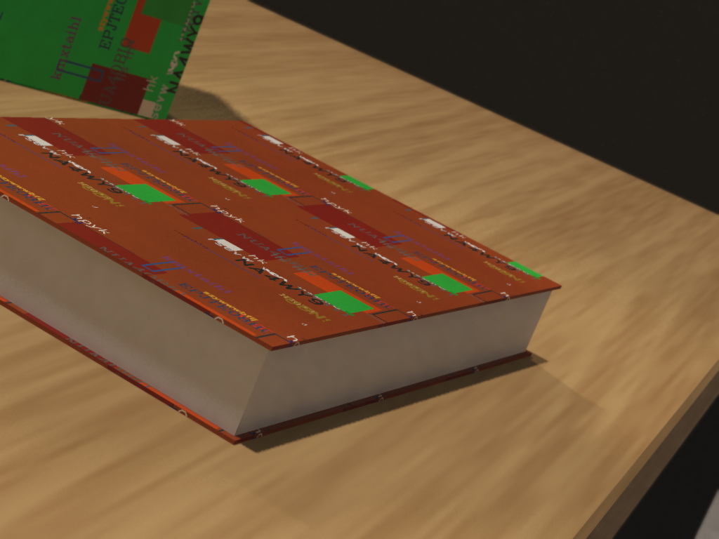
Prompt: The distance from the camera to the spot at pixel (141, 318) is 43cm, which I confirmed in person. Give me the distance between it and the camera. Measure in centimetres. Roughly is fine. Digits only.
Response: 43

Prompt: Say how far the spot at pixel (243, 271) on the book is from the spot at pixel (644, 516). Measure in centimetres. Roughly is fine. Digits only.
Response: 64

